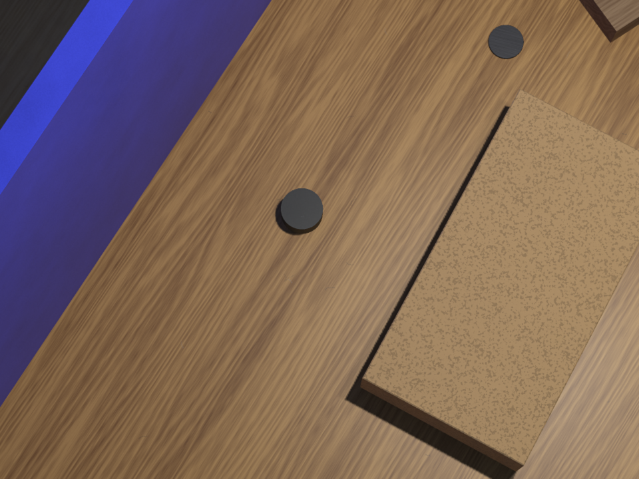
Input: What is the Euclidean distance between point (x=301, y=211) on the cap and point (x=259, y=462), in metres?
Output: about 0.18 metres
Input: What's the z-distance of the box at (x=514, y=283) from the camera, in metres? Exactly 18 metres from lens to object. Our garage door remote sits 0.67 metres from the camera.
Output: About 1.23 metres, going by the photo. Is 18 metres a typo?
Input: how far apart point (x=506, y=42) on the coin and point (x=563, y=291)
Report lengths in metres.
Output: about 0.2 metres
